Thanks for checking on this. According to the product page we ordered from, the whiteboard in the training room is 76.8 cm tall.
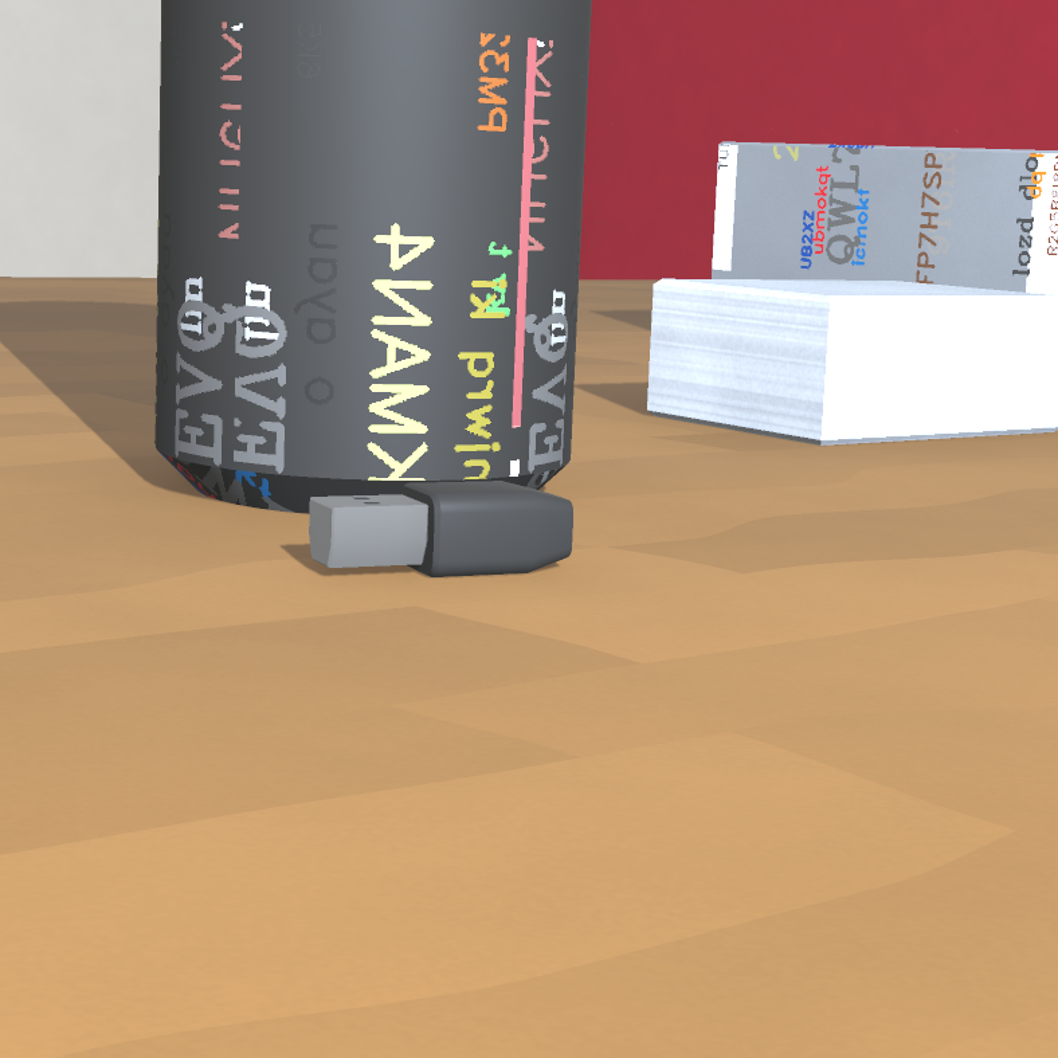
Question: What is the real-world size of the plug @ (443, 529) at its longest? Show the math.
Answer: Depth: about 25.8 cm
Opposite edges: (309, 532), (572, 526)
Apparent span = sqrt((572 - 309)^2 + (532 - 526)^2) = 263 px
Focal length: about 2180 px
Real span = depth * apparent span / focal length = 25.8 * 263 / 2180 = 3.1 cm
